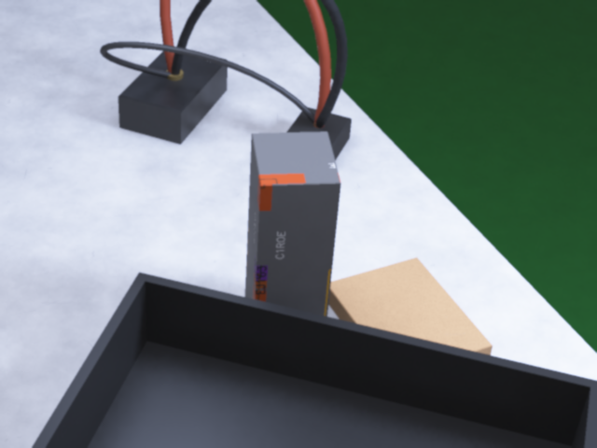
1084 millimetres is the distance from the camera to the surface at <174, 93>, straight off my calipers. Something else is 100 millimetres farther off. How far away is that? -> That would be 1184 millimetres.
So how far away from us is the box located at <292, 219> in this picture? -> Depth: 795 millimetres.
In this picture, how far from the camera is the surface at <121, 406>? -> That's 817 millimetres.
